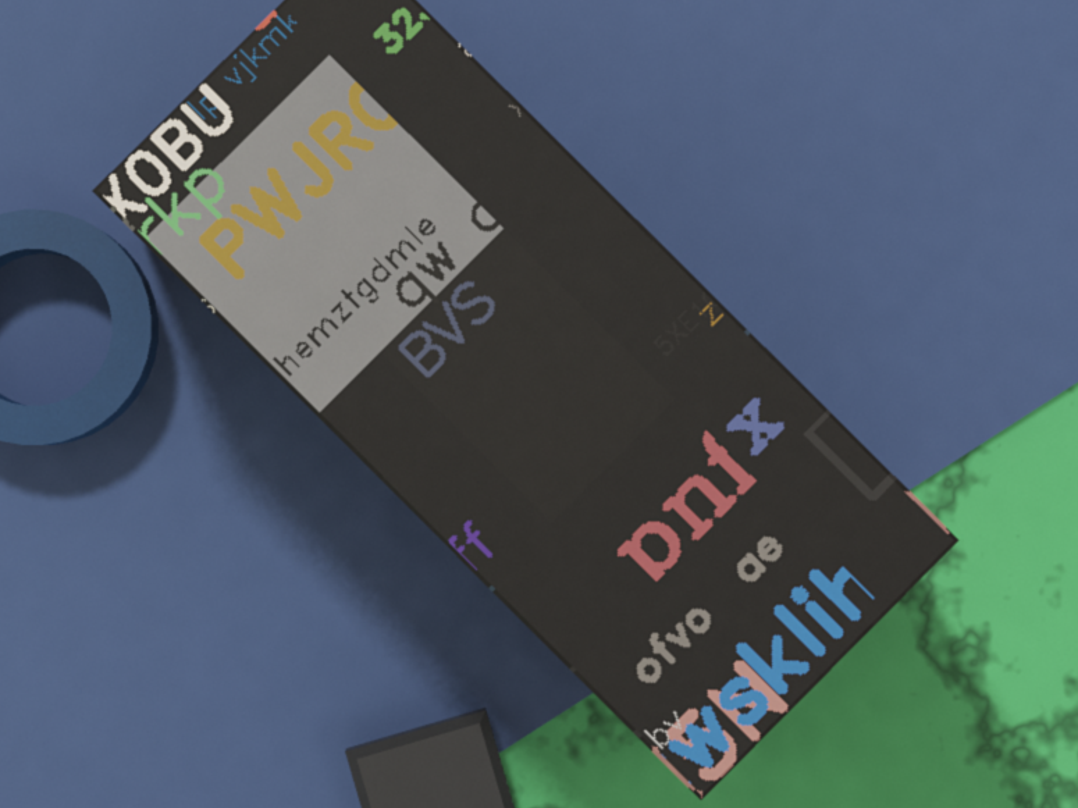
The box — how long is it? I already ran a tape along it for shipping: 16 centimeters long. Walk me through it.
Real size: about 16.0 cm (given)
No estimate is needed, so the answer is 16.0 cm.
